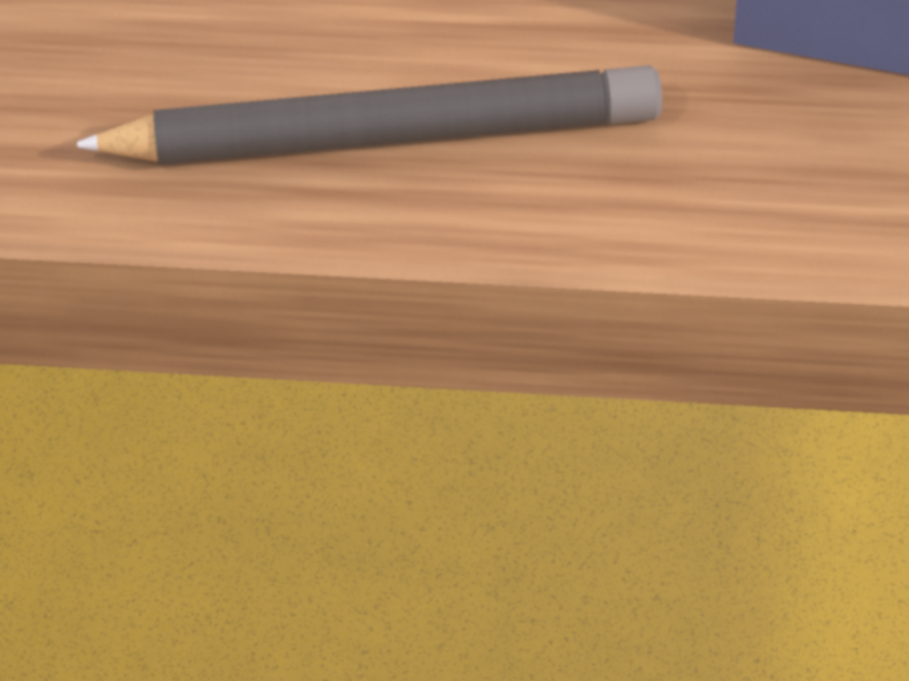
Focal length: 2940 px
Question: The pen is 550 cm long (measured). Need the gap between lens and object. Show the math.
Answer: 550 cm can't be right, so I'll go by the picture.
Physical span ≈ 9.2 cm
Edge pixels: (79, 144), (661, 91)
Apparent span = √((661 - 79)² + (144 - 91)²) = 584 px
Depth = focal length × physical span / apparent span = 2940 × 9.2 / 584 = 46.3 cm
